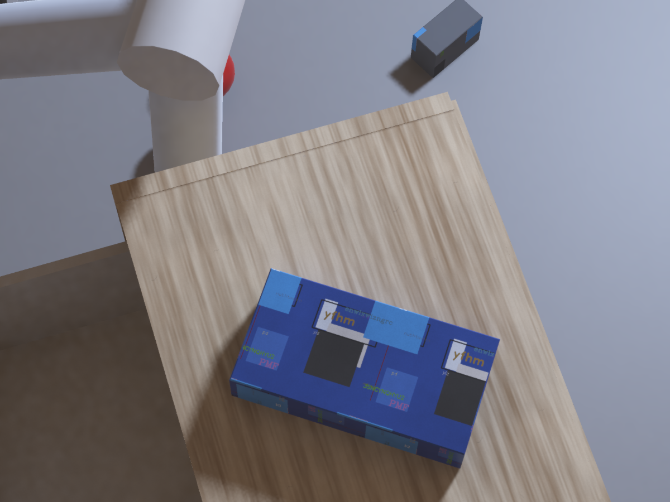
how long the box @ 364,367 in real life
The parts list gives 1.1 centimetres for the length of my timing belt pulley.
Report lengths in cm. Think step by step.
Distance from the camera ≈ 102.8 cm
Opposite edges: (247, 331), (479, 403)
Span in the image = √((479 - 247)² + (403 - 331)²) = 243 px
Focal length ≈ 1640 px
Physical span = distance from the camera × span in the image / focal length = 102.8 × 243 / 1640 = 15.2 cm
